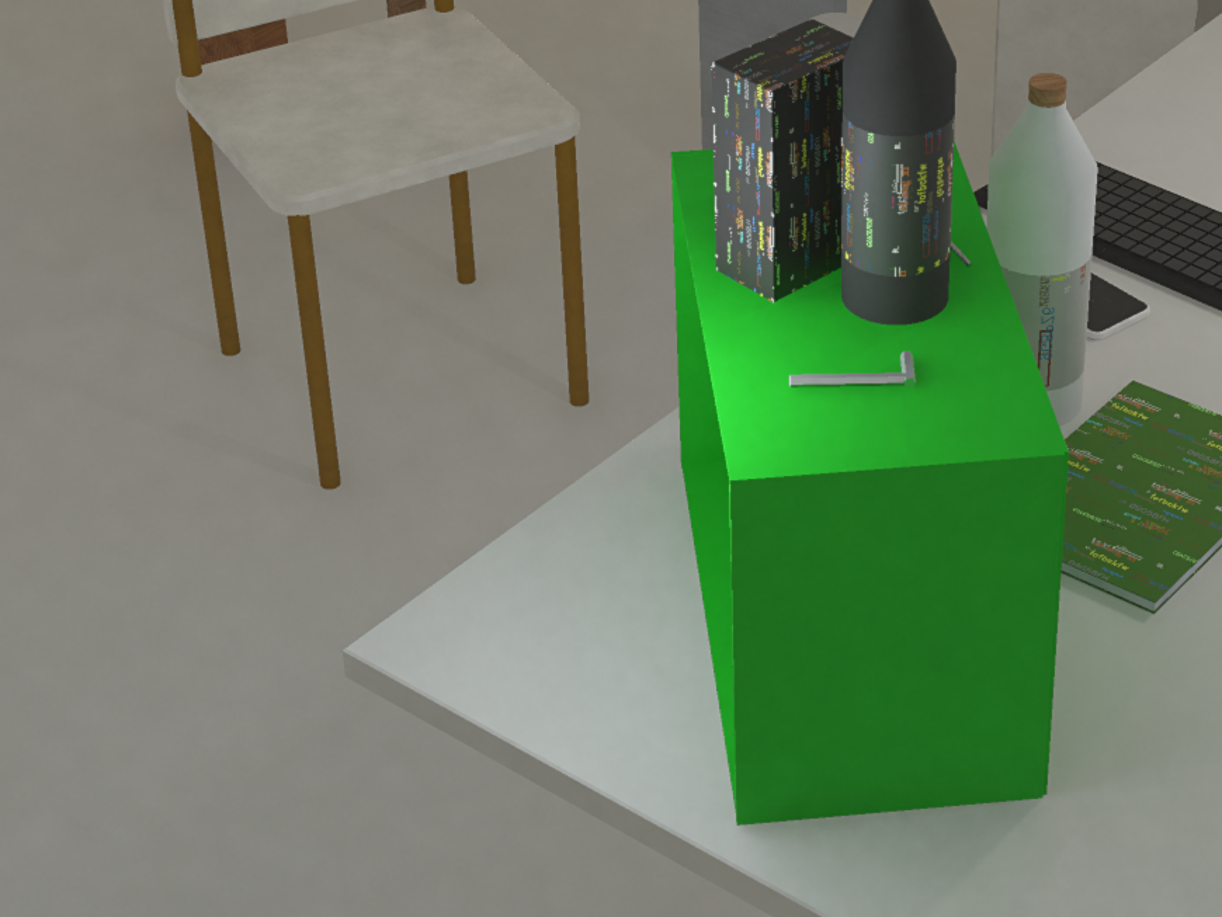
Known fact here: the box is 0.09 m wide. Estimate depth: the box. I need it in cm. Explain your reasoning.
Physical size ≈ 9.0 cm, as given
Edge pixels: (713, 156), (841, 162)
Apparent size = √((841 - 713)² + (162 - 156)²) = 128 px
Focal length ≈ 2640 px
Distance = focal length × physical size / apparent size = 2640 × 9.0 / 128 = 185.6 cm
